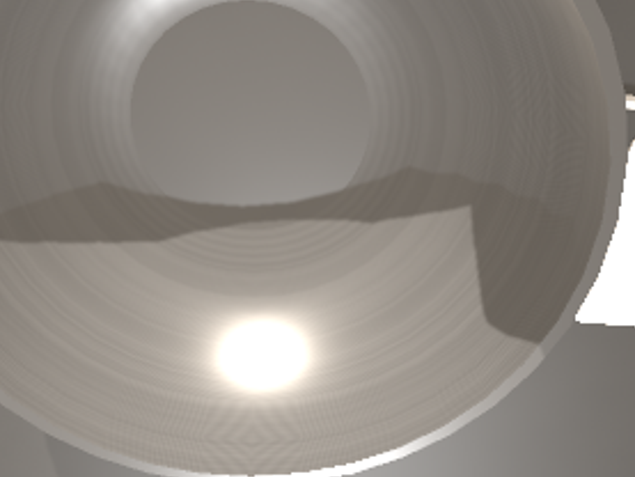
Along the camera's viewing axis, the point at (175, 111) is 199 millimeters out.
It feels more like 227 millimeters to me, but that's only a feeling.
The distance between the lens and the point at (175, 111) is 199 millimeters.
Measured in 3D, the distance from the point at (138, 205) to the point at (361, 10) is 69 millimeters.
